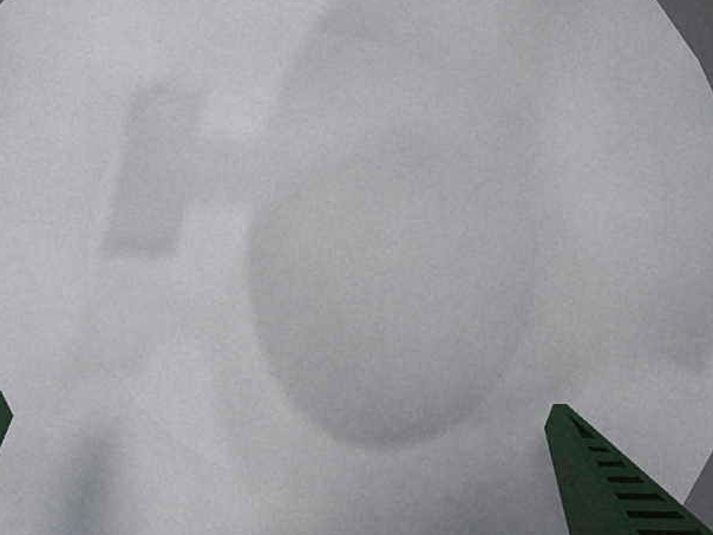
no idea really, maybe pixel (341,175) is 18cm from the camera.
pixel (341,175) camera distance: 15cm
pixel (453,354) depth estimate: 14cm
